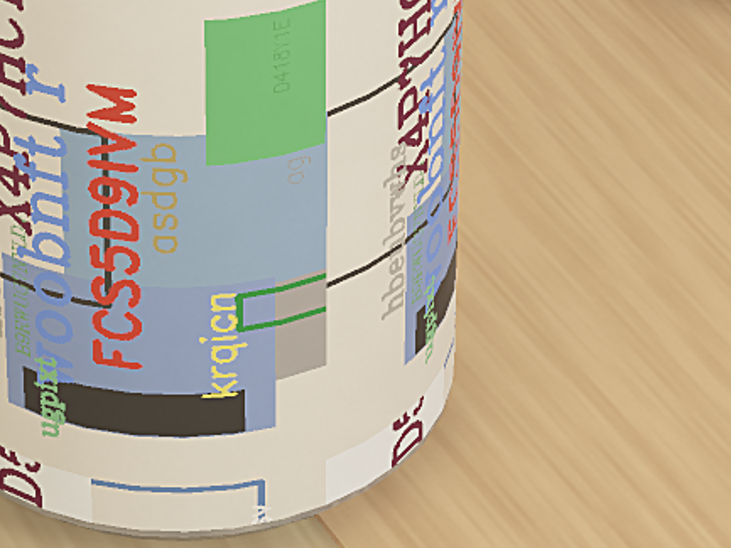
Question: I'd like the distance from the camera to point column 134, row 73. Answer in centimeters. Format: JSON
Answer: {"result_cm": 55.3}

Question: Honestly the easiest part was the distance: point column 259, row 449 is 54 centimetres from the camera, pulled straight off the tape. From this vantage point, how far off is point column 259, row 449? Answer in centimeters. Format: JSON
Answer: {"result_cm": 54}

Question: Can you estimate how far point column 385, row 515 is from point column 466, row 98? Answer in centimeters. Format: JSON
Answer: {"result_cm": 7.9}

